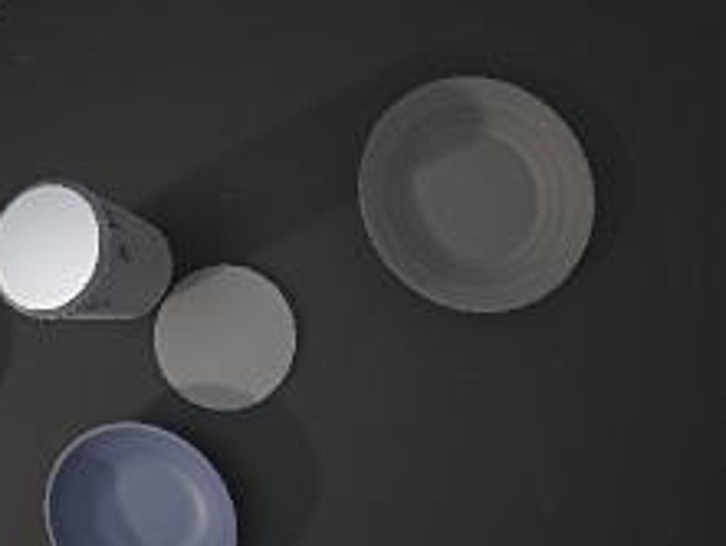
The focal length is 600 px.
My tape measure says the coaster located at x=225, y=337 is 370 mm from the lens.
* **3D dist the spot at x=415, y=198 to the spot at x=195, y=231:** 144 mm
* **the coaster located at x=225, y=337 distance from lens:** 370 mm
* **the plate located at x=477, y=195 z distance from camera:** 388 mm
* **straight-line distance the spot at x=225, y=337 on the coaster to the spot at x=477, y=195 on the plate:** 187 mm
